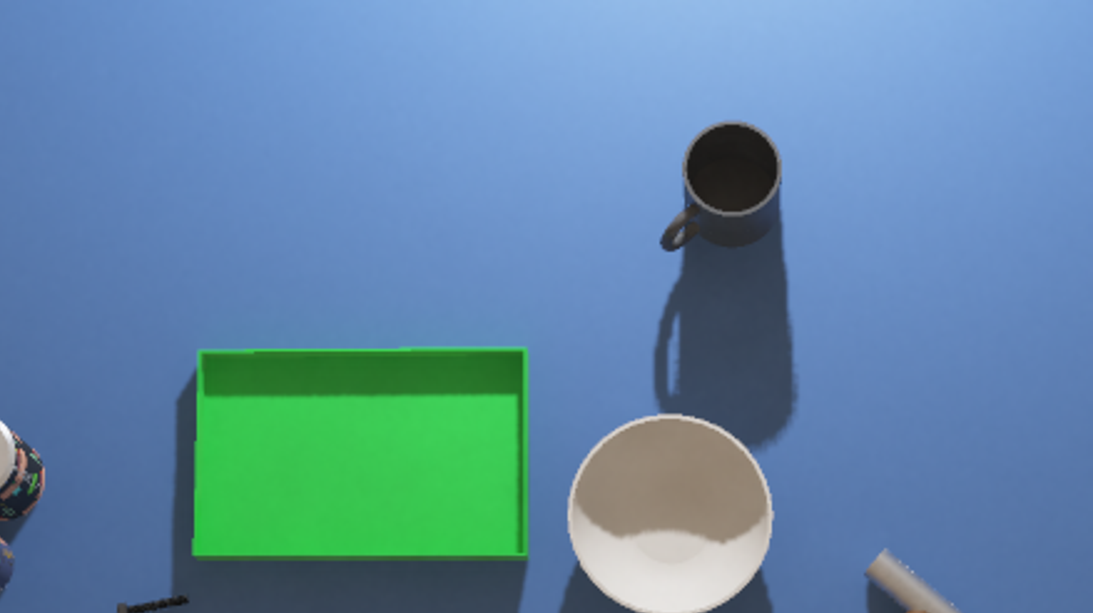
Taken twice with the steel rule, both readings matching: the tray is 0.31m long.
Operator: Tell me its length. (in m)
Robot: 0.31m
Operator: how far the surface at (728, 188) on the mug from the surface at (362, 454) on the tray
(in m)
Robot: 0.43m
